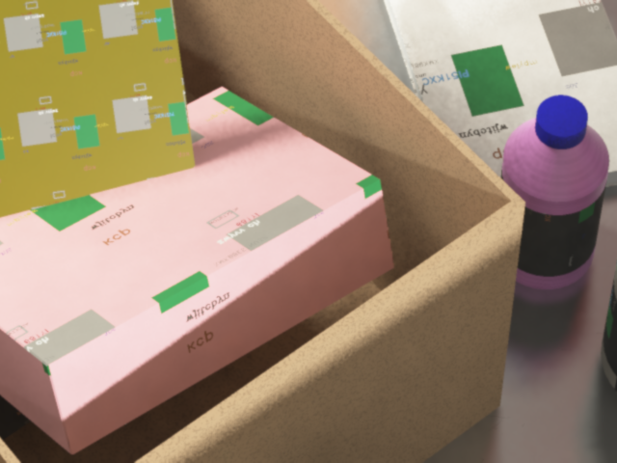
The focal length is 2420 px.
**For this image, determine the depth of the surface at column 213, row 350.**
4.2 ft

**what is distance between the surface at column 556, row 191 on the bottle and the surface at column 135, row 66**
0.9 ft

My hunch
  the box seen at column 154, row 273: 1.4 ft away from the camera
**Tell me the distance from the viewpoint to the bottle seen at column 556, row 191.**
4.6 ft

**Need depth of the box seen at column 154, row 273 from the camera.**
4.2 ft

